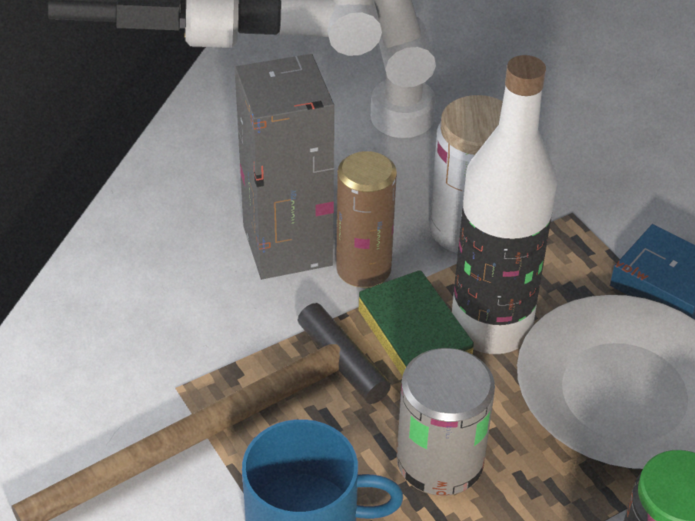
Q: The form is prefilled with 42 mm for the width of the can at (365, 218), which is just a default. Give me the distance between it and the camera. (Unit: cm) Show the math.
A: True size ≈ 5.2 cm
Edges: (336, 219), (393, 220)
Size in pixels = √((393 - 336)² + (220 - 219)²) = 57 px
Focal length ≈ 1380 px
Depth = focal length × true size / size in pixels = 1380 × 5.2 / 57 = 125.9 cm
